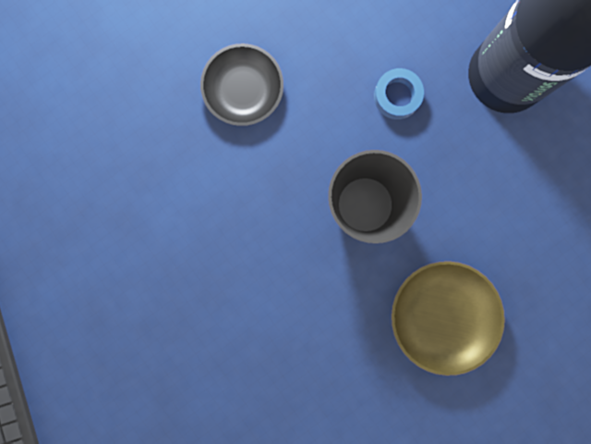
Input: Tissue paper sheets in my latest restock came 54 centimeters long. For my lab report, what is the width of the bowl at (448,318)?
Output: I'd put it at 11.6 centimeters.
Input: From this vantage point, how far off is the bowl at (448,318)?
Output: Looks like 71.3 centimeters.
